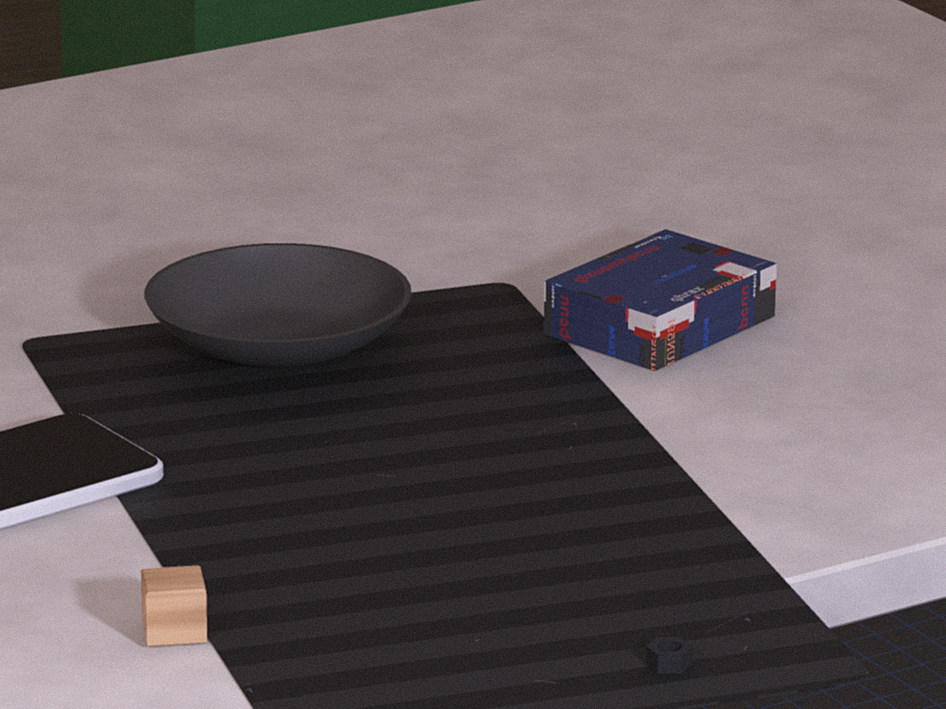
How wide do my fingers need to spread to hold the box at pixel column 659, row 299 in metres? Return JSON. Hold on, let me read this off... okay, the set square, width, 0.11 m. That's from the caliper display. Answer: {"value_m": 0.1}
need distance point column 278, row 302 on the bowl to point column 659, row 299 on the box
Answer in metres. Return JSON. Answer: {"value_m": 0.19}
